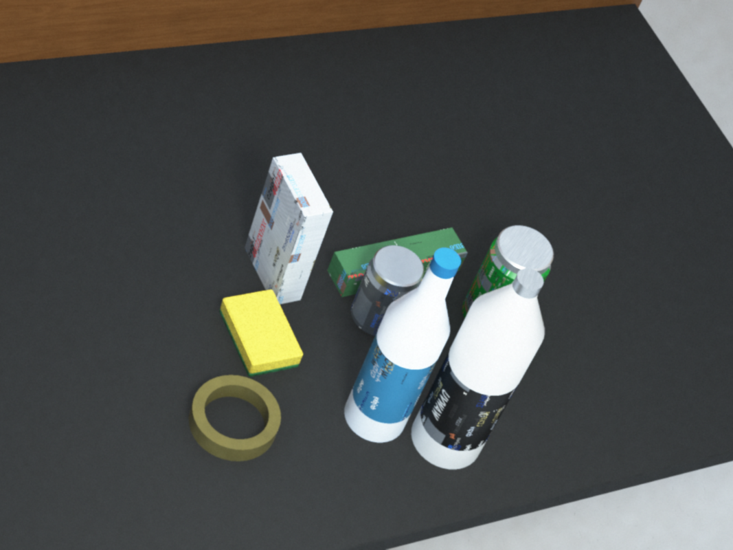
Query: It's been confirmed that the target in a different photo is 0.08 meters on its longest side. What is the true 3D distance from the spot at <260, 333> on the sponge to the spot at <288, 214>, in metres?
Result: approximately 0.15 meters
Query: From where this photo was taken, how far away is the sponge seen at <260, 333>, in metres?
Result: approximately 1.98 meters
